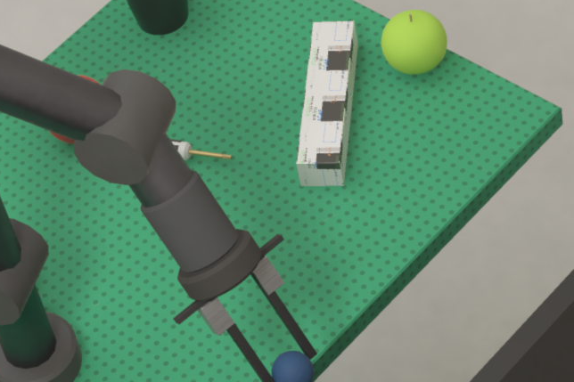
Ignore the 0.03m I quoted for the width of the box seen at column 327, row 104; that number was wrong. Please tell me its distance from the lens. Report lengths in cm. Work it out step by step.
True size ≈ 5.0 cm
Endpoints: (304, 101), (351, 106)
Size in the image = √((351 - 304)² + (106 - 101)²) = 47 px
Focal length ≈ 2180 px
Depth = focal length × true size / size in the image = 2180 × 5.0 / 47 = 231.9 cm
